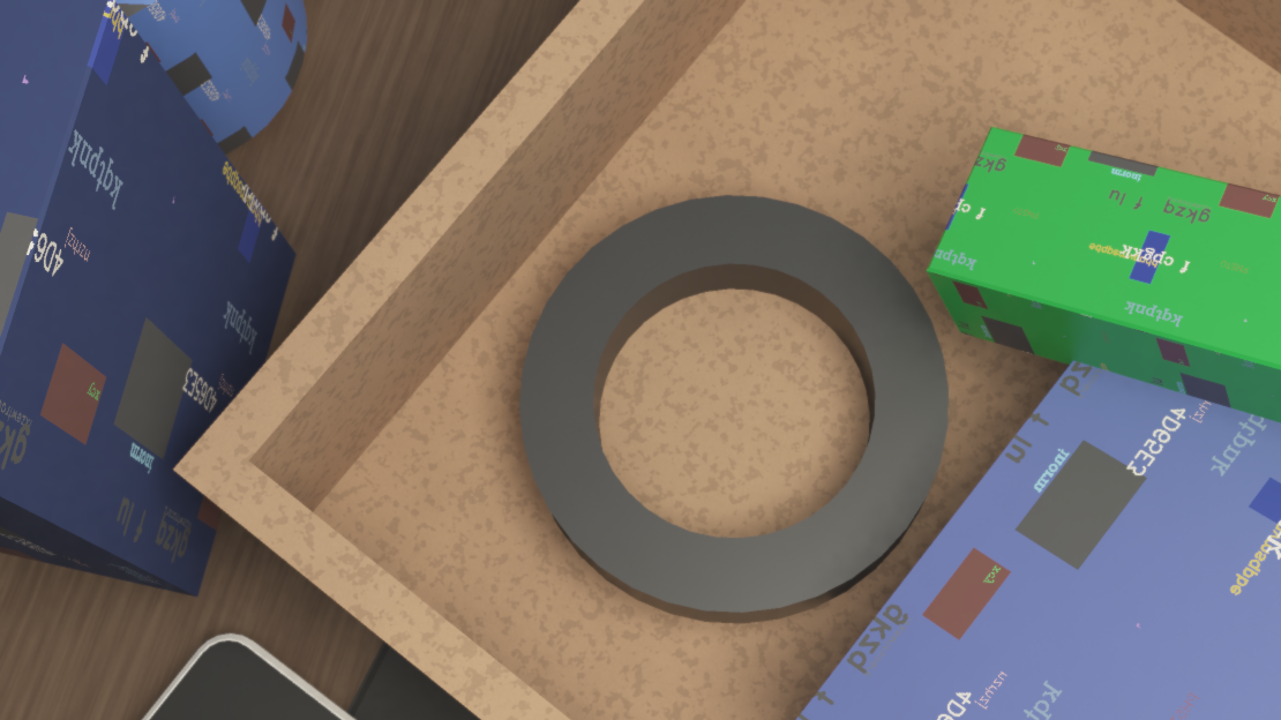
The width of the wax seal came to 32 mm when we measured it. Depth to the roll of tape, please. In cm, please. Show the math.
Actual size ≈ 11.5 cm
Opposite edges: (546, 502), (925, 313)
Size in the image = √((925 - 546)² + (502 - 313)²) = 424 px
Focal length ≈ 1970 px
Depth = focal length × actual size / size in the image = 1970 × 11.5 / 424 = 53.4 cm
